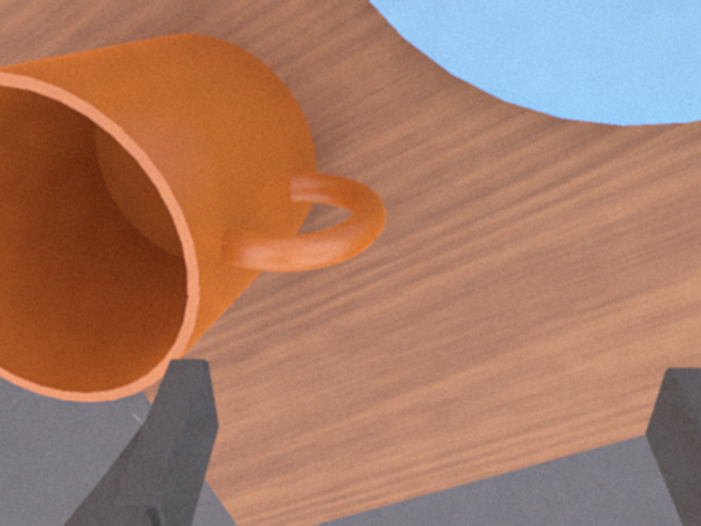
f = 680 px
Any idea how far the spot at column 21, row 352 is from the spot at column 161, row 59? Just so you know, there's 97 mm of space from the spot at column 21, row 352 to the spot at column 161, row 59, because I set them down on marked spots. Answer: 97 mm
